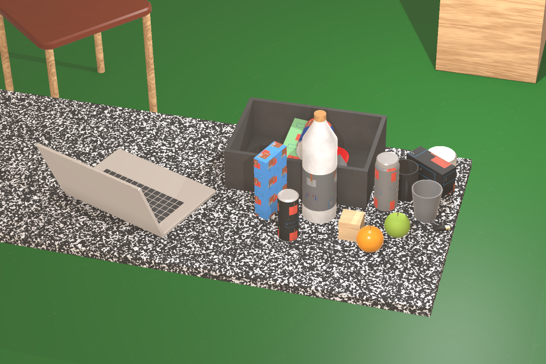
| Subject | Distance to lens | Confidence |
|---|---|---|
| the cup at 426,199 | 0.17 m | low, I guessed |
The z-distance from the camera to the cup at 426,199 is 3.53 m.
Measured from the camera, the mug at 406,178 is 3.61 m away.
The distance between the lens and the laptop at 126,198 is 3.47 m.
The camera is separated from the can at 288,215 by 3.48 m.
